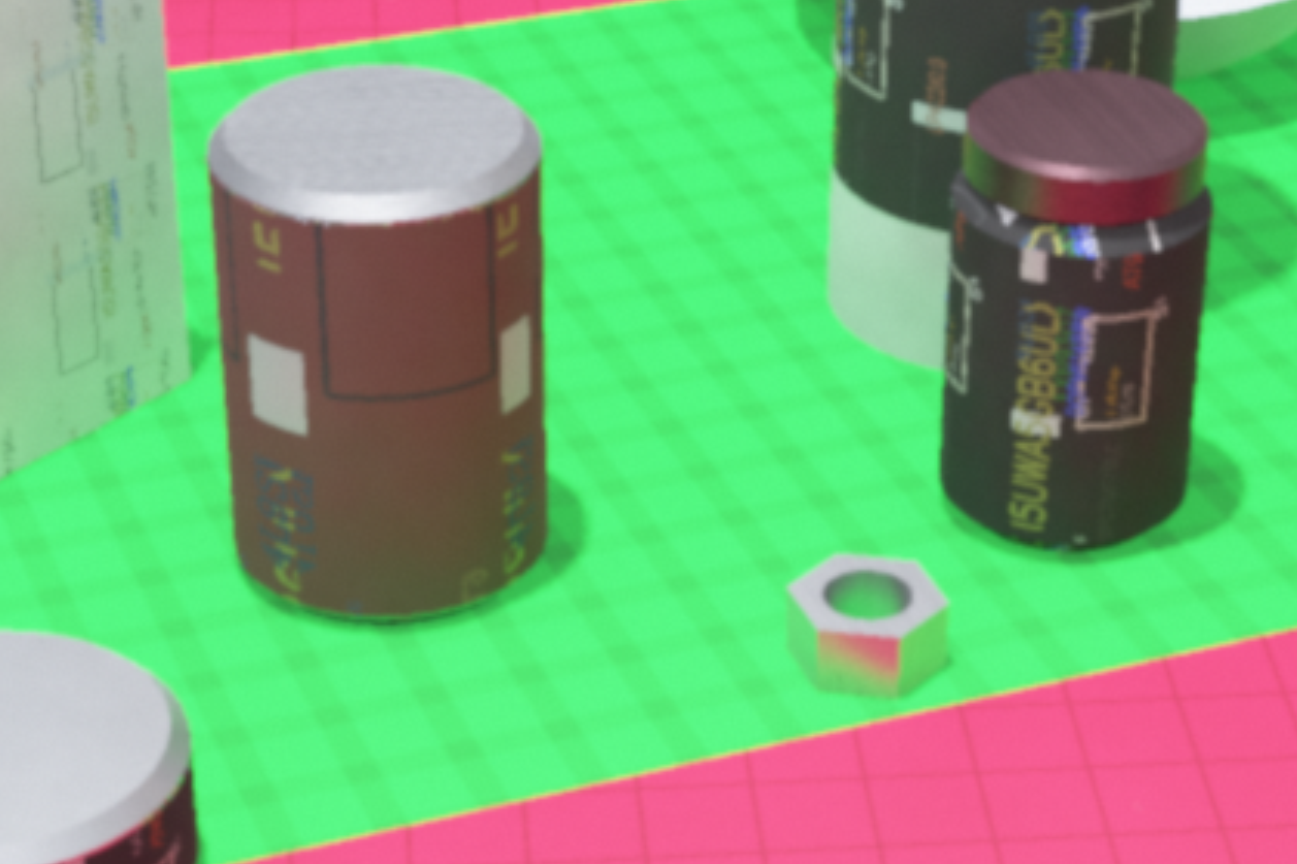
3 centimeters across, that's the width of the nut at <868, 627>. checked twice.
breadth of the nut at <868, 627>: 3 centimeters
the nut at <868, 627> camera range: 70 centimeters
